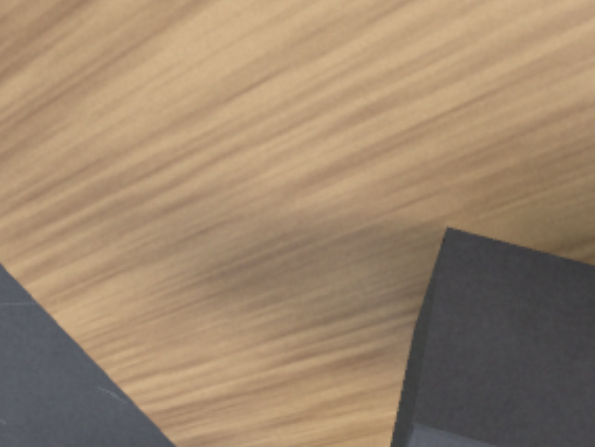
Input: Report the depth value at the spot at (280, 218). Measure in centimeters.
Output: Around 22.2 centimetres.
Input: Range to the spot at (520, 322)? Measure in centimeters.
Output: Estimated at 17.4 centimetres.
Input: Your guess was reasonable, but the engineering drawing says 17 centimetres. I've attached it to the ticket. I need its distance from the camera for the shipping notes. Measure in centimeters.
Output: 17 centimetres from the camera.
